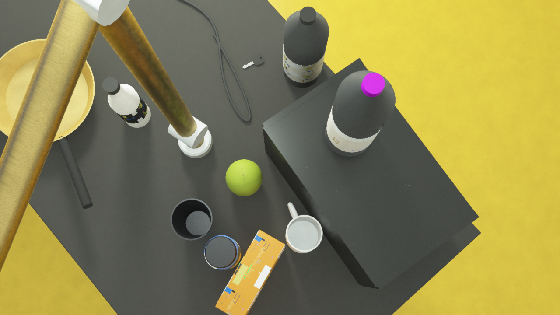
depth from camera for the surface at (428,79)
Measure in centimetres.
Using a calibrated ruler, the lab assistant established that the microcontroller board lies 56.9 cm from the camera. 204.7 cm
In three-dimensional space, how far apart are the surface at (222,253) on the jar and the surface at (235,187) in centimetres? 15.1 cm
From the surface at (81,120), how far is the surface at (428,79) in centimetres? 116.1 cm
